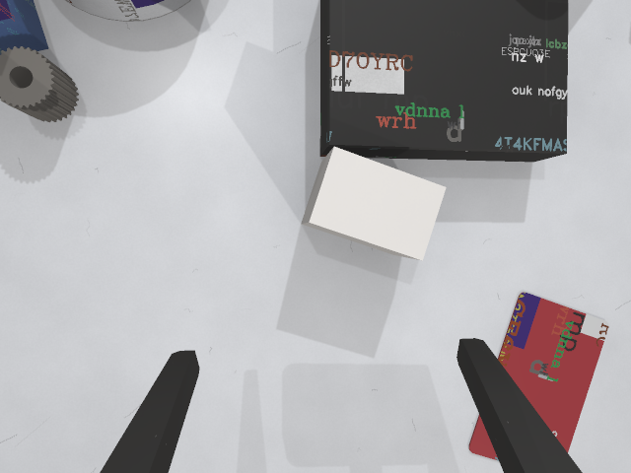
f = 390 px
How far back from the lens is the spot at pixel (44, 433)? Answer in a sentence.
It's about 17.3 cm away.
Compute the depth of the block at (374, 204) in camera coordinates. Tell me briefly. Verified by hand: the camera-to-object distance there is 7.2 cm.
7.2 cm.
